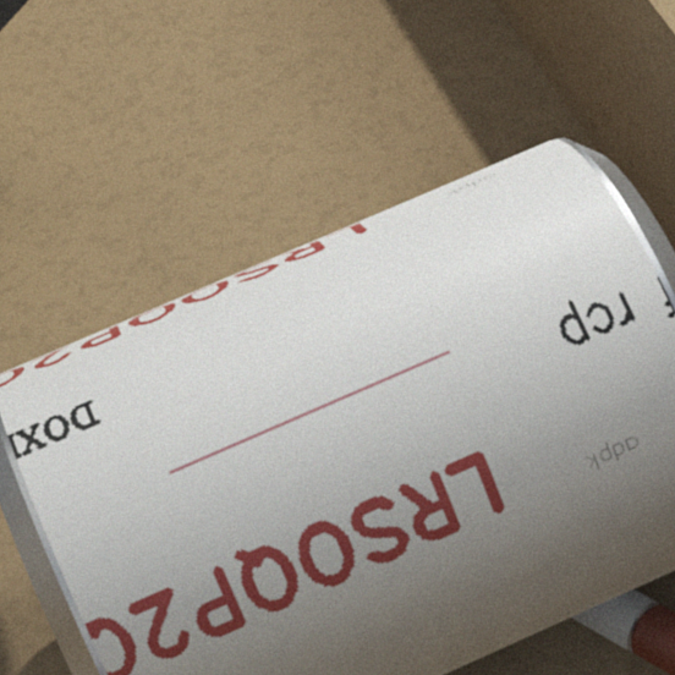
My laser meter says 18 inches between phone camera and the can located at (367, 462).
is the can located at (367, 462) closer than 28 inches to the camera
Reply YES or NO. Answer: YES
